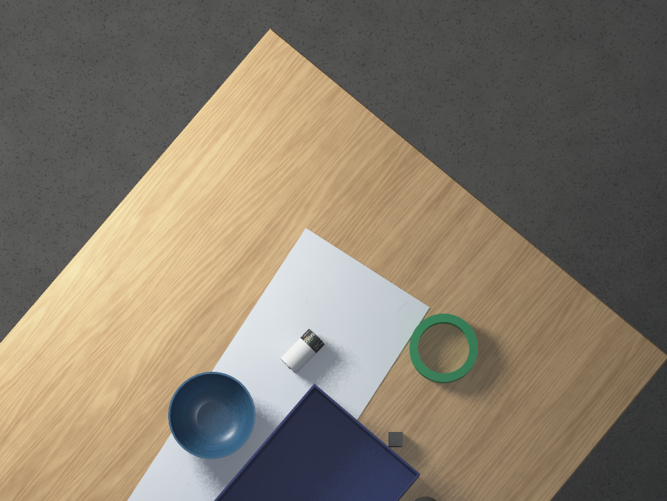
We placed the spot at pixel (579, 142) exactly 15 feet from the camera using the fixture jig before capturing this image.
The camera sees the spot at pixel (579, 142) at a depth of 15 feet.
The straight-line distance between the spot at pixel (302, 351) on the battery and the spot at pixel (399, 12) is 3.8 feet.
